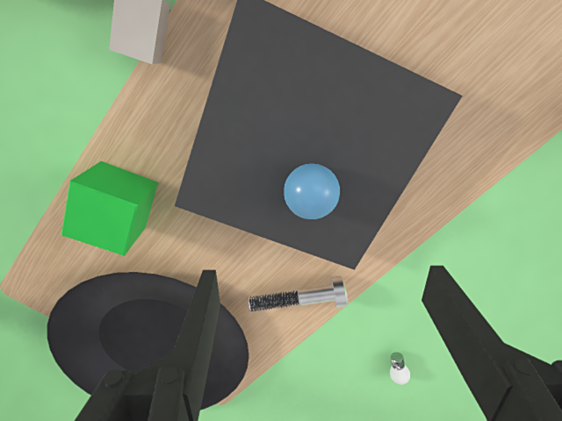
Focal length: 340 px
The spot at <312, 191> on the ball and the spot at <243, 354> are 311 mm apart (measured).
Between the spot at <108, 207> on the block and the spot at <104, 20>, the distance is 183 mm.
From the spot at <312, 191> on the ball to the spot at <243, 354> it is 311 mm.
